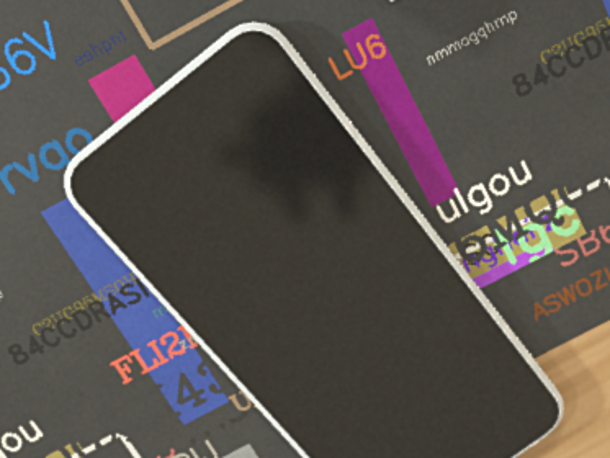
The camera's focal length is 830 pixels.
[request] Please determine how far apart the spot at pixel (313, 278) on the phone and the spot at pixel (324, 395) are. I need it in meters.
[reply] About 0.037 m.
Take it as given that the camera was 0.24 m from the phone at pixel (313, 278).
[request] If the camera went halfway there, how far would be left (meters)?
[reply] That would be 0.12 m.
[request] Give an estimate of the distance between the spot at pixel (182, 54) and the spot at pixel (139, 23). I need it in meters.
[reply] I get 0.014 m.
